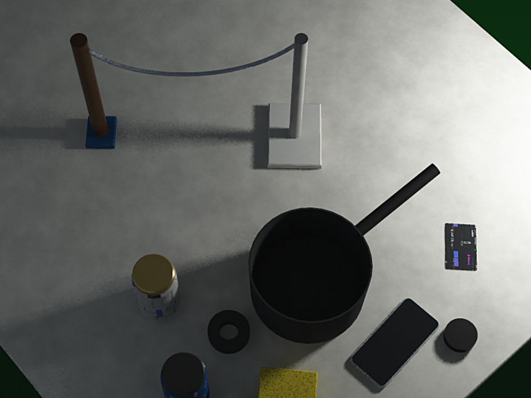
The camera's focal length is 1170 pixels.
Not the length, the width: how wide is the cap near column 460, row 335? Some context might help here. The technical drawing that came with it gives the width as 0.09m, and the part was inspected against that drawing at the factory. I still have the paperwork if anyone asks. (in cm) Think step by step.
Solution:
Actual size = 9.0 cm (your figure)
So the width is 9.0 cm.
